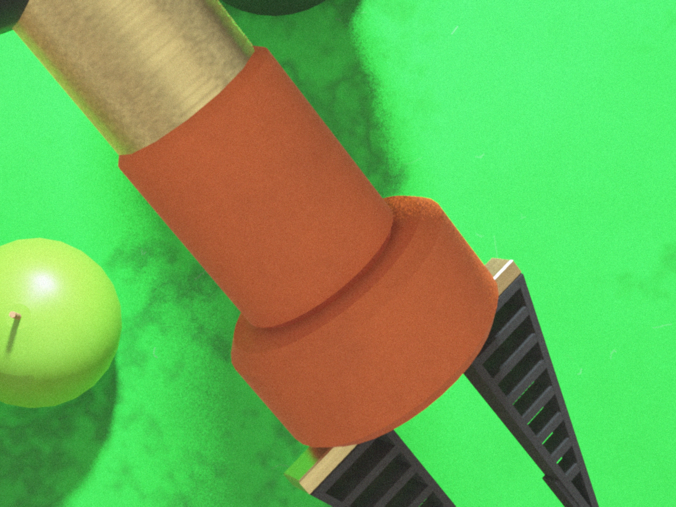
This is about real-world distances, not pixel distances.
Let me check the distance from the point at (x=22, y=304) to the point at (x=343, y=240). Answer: 8 inches
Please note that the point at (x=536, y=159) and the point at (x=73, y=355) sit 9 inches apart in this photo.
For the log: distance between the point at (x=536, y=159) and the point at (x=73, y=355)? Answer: 9 inches
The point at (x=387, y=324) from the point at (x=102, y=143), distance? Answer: 11 inches
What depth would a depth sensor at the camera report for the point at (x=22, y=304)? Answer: 22 inches
